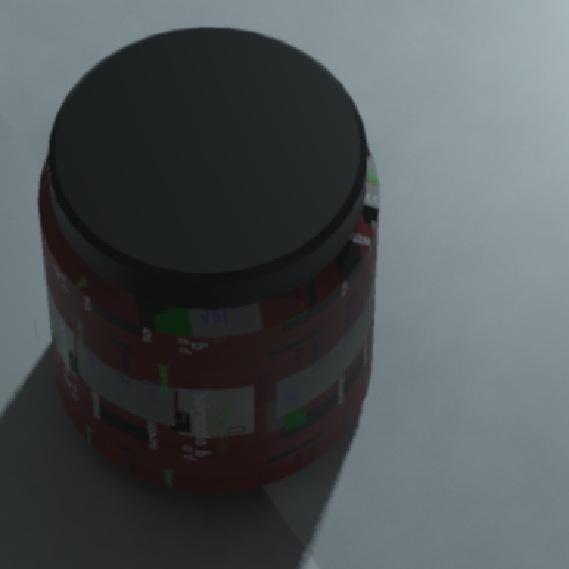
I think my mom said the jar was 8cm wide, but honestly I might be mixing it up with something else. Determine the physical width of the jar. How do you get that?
Depth ≈ 83.4 cm
Edges: (43, 259), (376, 259)
Span in pixels = 376 - 43 = 333 px
Focal length ≈ 3290 px
Real span = depth × span in pixels / focal length = 83.4 × 333 / 3290 = 8.4 cm
